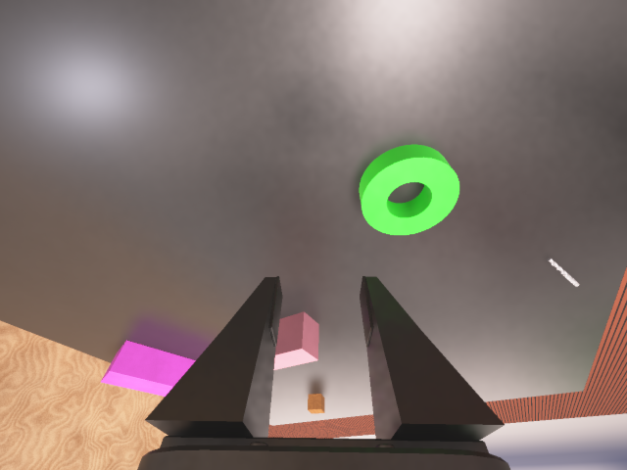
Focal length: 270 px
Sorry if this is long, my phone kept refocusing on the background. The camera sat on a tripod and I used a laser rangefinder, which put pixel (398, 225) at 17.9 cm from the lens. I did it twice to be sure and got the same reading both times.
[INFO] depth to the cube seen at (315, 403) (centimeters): 46.2
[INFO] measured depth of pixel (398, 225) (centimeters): 17.9
